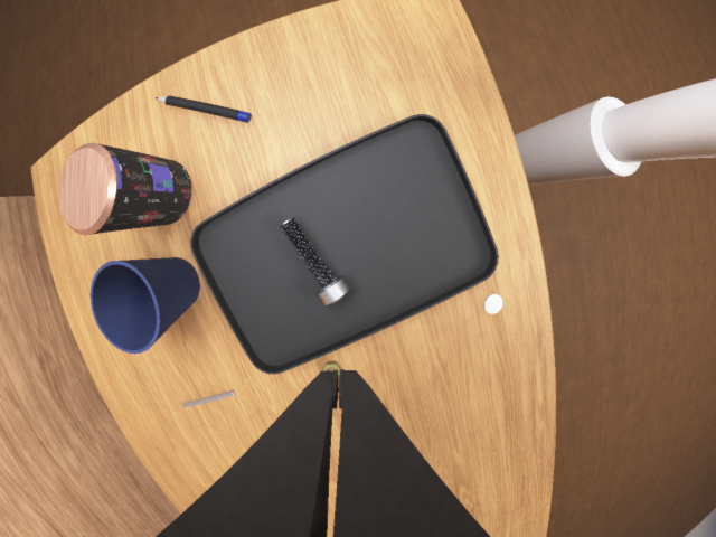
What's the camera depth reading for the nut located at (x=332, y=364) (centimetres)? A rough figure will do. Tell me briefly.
31 centimeters.

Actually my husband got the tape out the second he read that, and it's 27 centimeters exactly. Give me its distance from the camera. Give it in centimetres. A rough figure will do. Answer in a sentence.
The camera is 27 centimeters from the nut located at (x=332, y=364).

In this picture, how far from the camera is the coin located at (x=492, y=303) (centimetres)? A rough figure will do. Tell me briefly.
27 centimeters from the camera.

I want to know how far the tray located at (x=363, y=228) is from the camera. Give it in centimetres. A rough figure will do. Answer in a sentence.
That's 25 centimeters.

